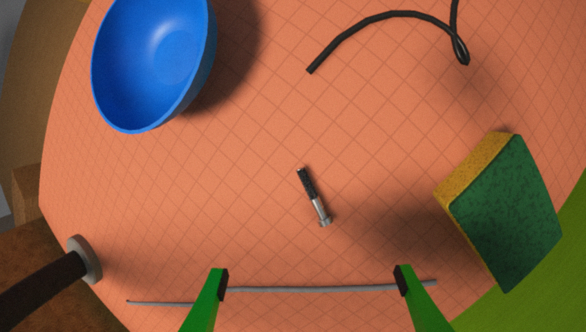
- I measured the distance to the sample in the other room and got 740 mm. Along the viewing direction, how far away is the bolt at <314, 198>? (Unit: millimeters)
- 184 mm
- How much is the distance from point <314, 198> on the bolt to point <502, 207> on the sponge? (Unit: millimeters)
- 140 mm
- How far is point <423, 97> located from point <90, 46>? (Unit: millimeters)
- 382 mm
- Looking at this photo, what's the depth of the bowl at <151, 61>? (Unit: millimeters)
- 198 mm
